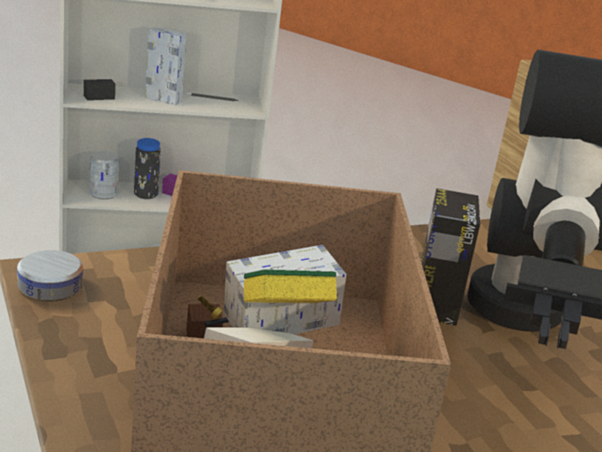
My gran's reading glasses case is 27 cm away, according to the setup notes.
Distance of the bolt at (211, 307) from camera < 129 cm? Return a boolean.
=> true
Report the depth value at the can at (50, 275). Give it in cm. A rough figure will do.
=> around 118 cm
